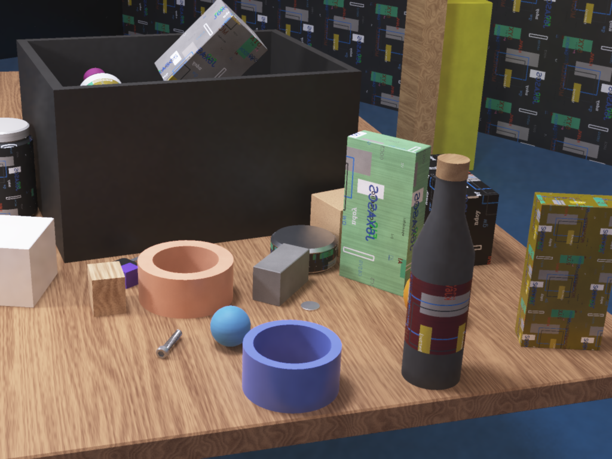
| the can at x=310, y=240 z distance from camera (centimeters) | 116.5 |
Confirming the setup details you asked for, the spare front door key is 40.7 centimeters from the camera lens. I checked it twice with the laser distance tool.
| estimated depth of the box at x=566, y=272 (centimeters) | 97.2 |
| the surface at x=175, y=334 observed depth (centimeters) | 98.2 |
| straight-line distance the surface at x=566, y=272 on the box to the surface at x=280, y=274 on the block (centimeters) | 31.3 |
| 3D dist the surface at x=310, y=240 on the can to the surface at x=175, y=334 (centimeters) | 25.2 |
